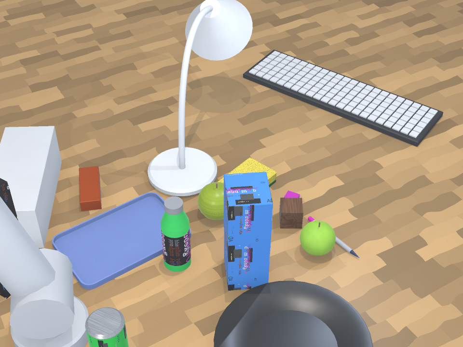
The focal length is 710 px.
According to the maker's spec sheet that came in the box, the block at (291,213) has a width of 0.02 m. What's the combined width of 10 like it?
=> 0.2 m
